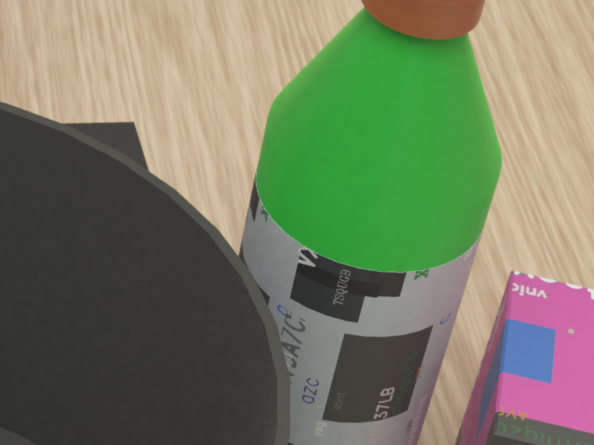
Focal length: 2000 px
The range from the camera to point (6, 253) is 541 millimeters.
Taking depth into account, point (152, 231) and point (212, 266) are 24 millimeters apart.
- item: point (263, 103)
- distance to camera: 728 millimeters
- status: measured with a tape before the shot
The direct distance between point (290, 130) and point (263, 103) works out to 232 millimeters.
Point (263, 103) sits 728 millimeters from the camera.
